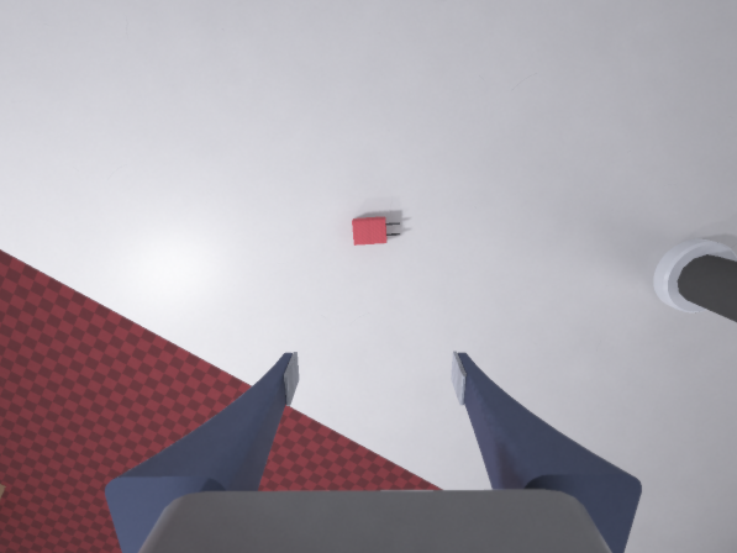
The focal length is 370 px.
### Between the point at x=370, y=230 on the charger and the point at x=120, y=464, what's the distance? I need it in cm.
Approx. 158.9 cm.

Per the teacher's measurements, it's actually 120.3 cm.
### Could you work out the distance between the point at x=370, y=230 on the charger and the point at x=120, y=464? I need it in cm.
120.3 cm.

